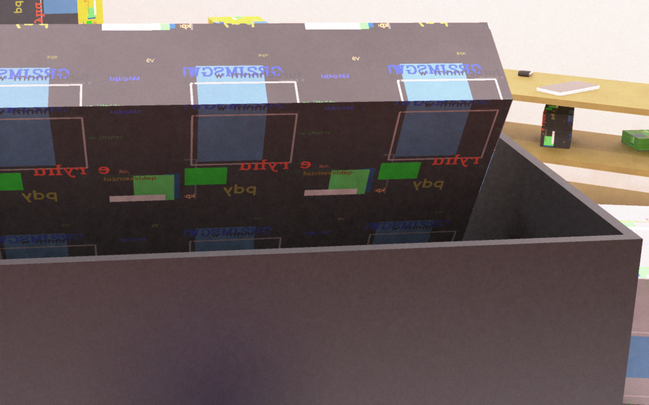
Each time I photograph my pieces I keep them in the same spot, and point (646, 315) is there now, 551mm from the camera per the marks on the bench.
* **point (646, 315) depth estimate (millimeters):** 551
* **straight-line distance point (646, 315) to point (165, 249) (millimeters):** 266
